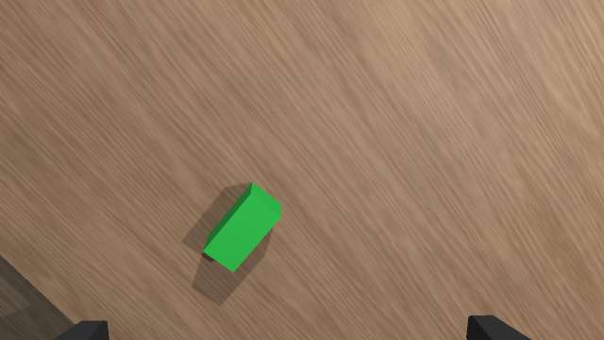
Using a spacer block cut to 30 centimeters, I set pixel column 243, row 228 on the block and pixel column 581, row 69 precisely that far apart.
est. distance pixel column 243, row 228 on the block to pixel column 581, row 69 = 30 centimeters.
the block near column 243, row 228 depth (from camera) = 37 centimeters.
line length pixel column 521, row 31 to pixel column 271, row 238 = 26 centimeters.
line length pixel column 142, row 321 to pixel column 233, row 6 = 28 centimeters.
